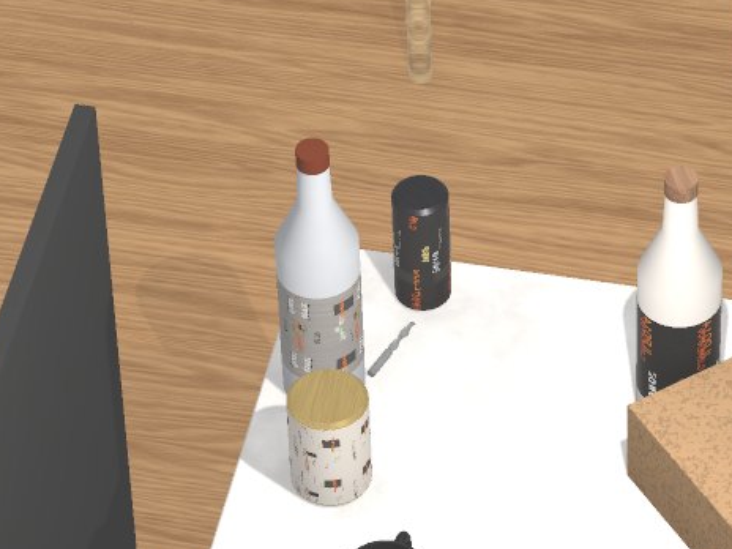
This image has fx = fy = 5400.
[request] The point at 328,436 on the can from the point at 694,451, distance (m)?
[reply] 0.33 m.
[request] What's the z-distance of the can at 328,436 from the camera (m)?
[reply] 4.81 m.
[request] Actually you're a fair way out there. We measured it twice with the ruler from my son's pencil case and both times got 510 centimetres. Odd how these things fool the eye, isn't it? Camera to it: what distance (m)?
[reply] 5.1 m.
